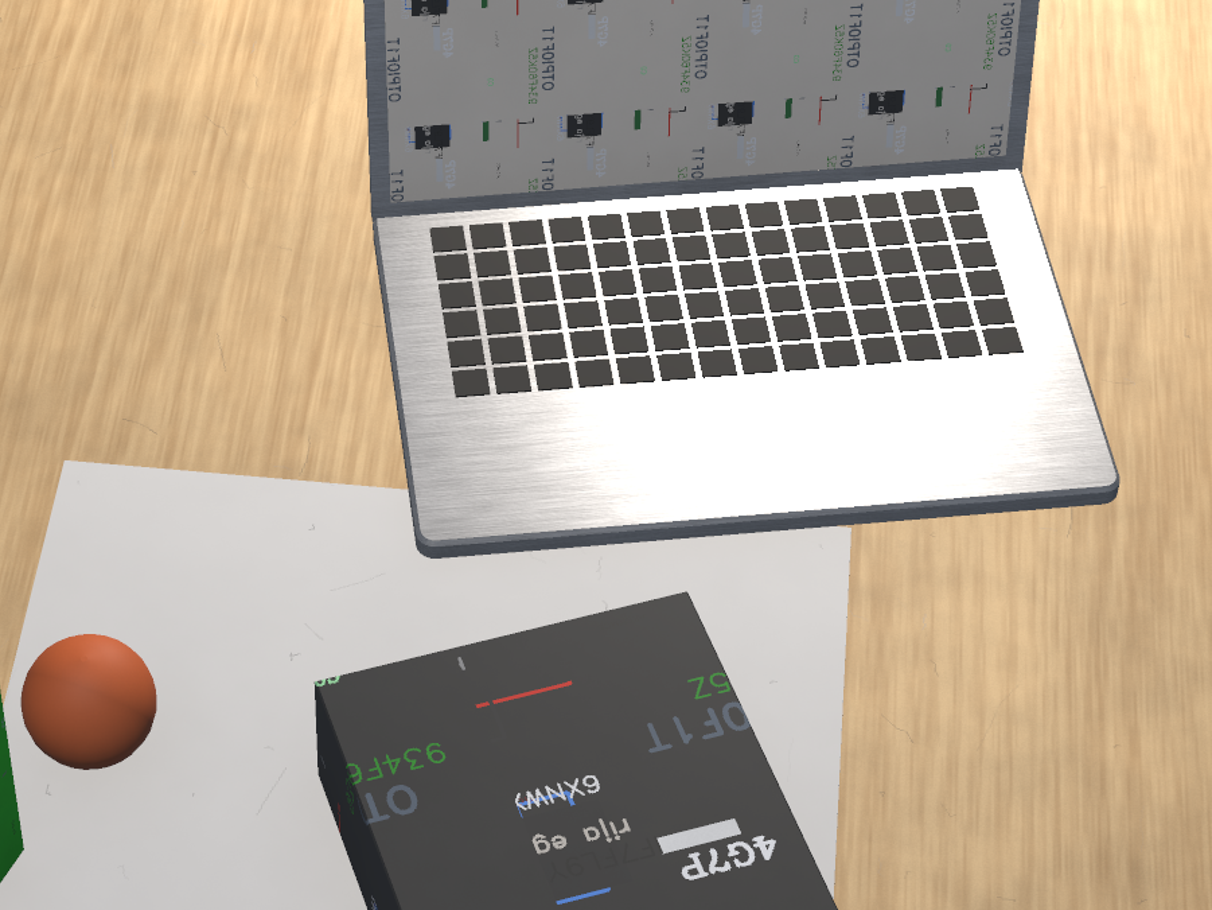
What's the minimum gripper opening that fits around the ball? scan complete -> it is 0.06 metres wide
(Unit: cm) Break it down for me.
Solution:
Physical span = 6.0 cm (from the question)
Answer: 6.0 cm
